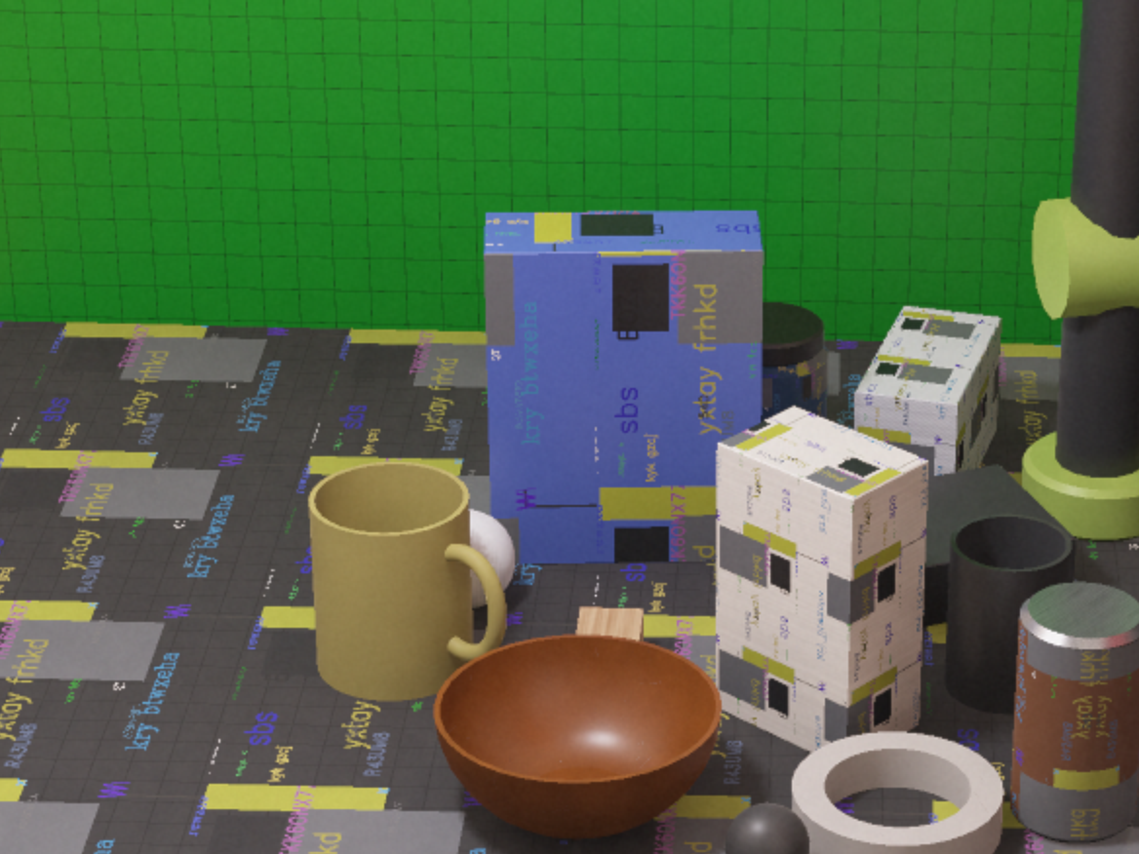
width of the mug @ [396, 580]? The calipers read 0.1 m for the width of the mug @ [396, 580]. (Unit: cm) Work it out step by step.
Real span ≈ 10.0 cm (your figure)
So the width is 10.0 cm.
